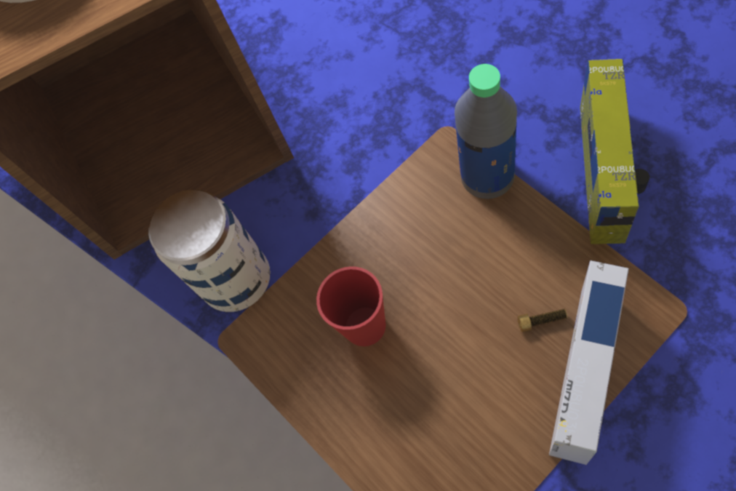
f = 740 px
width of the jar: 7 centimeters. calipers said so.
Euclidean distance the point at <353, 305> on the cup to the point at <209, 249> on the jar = 15 centimeters
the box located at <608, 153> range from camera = 67 centimeters
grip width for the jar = 7 centimeters
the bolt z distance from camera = 68 centimeters
